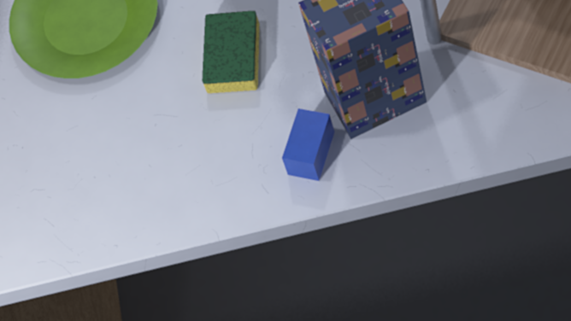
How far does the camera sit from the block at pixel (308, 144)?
1.73 m
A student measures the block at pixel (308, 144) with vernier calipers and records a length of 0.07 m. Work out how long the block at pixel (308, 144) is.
0.07 m
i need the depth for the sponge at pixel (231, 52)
1.87 m
